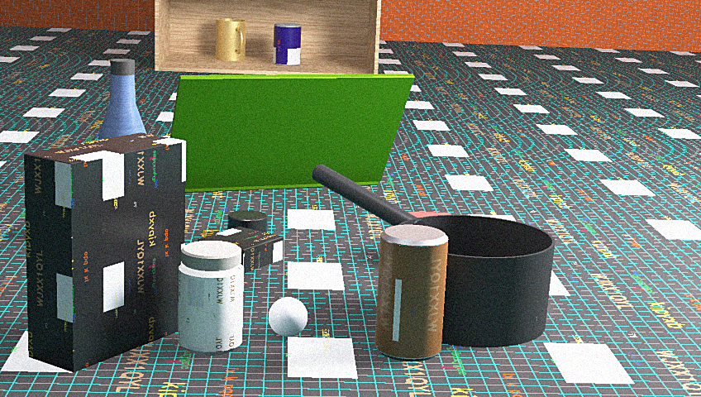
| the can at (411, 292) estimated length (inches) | 5 |
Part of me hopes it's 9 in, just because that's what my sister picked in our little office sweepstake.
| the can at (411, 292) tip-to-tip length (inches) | 5 |
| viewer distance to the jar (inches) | 44 |
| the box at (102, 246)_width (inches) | 6 |
